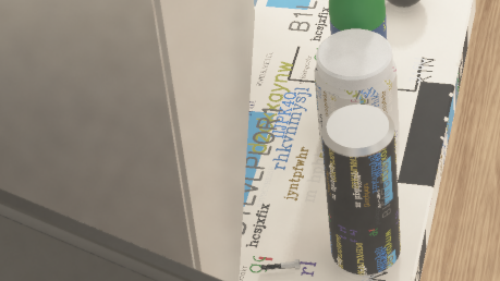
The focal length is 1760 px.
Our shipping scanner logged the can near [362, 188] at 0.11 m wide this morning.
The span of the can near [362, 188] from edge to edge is 0.11 m.
